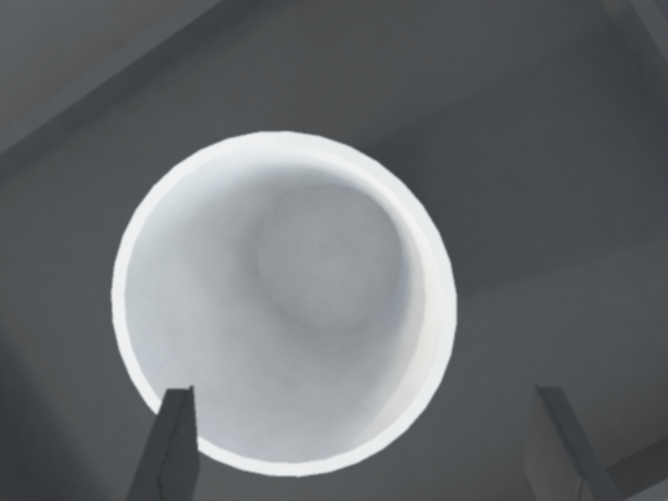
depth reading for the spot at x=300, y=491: 27cm.
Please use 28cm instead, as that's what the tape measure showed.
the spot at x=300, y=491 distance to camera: 28cm.
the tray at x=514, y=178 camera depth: 25cm.
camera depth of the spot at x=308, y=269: 26cm.
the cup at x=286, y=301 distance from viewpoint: 27cm.
